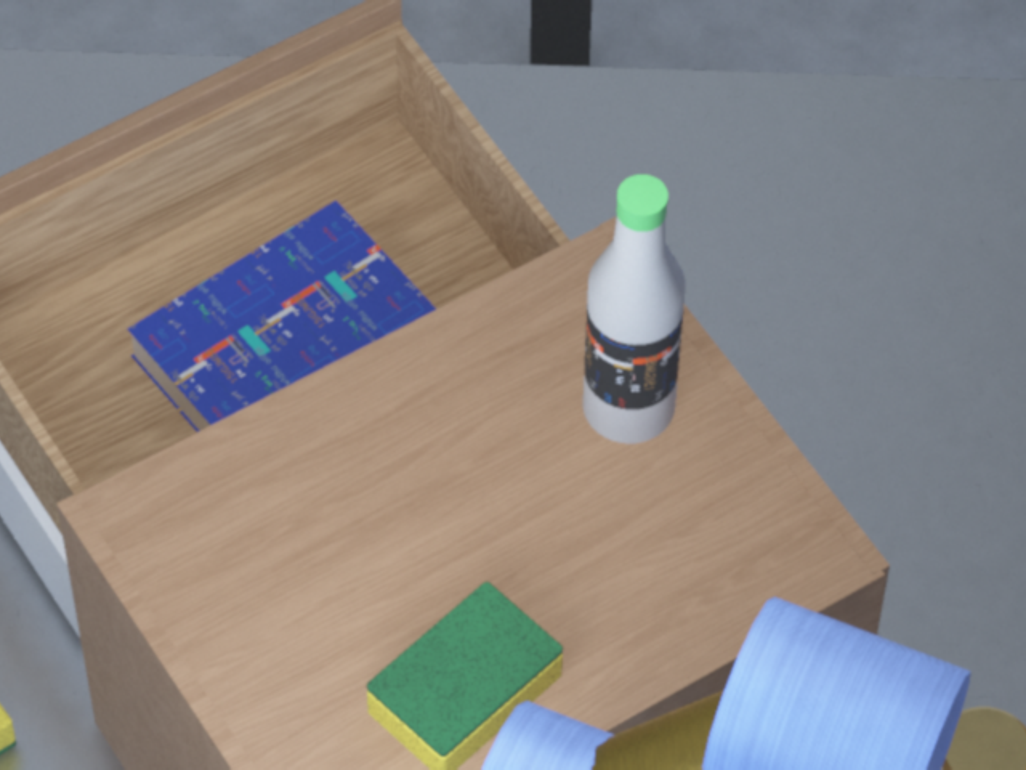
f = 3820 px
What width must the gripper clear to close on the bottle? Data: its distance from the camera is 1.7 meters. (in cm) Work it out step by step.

Distance = 170.0 cm, as given
Opposite edges: (587, 305), (681, 312)
Apparent size = √((681 − 587)² + (312 − 305)²) = 94 px
True size = distance × apparent size ÷ focal length = 170.0 × 94 ÷ 3820 = 4.2 cm
